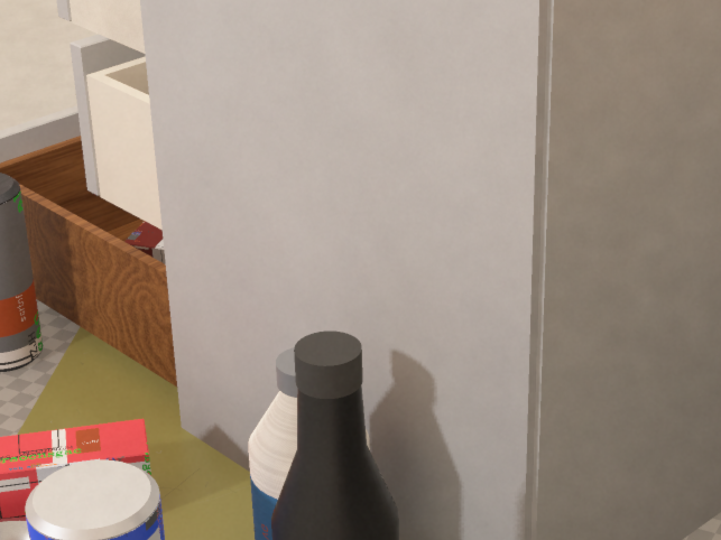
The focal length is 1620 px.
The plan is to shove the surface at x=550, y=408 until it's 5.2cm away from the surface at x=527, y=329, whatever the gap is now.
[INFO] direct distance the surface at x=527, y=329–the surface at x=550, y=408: 5.1cm
